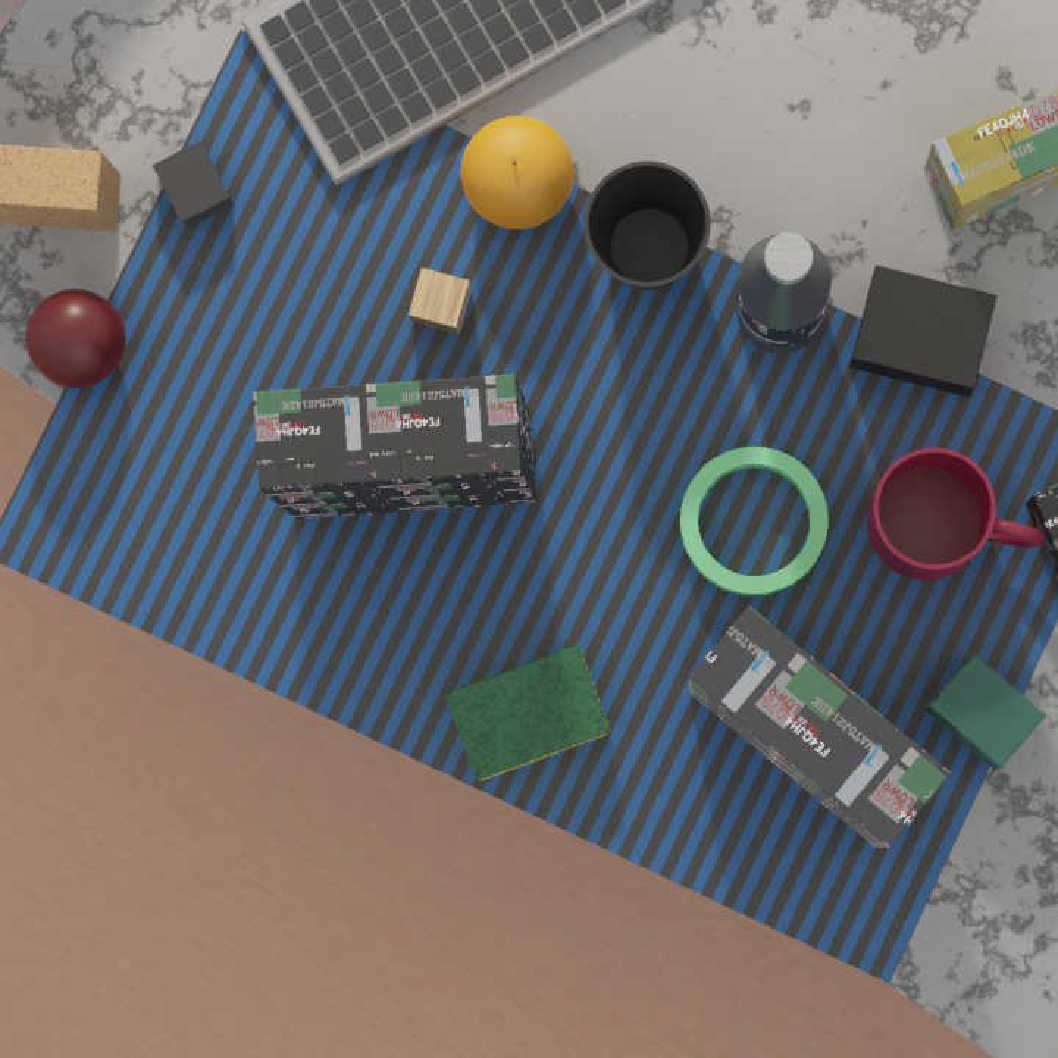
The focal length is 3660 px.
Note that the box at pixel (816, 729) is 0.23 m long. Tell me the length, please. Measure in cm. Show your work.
True size = 23.0 cm (given)
So the length is 23.0 cm.
